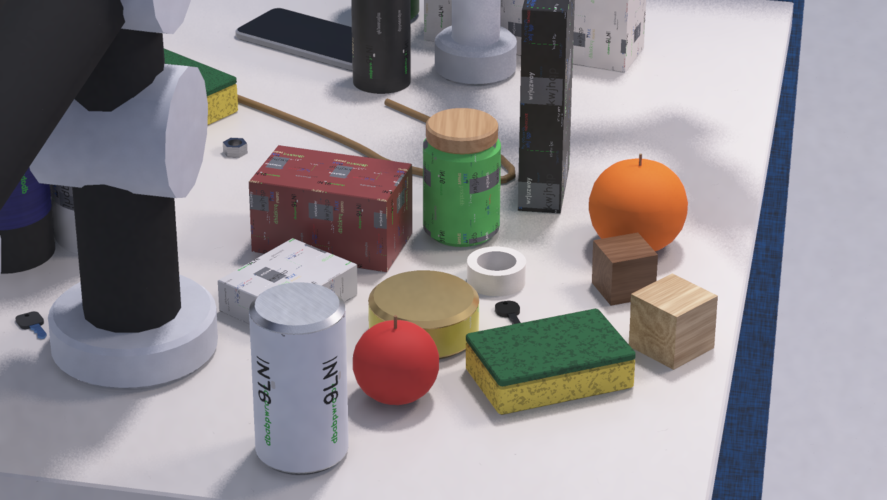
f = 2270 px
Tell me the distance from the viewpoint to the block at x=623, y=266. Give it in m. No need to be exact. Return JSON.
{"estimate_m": 1.8}

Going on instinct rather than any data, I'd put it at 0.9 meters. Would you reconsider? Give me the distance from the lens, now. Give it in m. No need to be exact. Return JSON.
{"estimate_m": 1.8}

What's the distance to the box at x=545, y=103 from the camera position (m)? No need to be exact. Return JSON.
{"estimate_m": 1.9}

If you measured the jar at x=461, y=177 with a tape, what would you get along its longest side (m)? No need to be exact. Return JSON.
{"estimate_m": 0.1}

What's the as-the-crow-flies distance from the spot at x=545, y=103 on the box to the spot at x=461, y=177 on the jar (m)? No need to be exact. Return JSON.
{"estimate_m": 0.1}

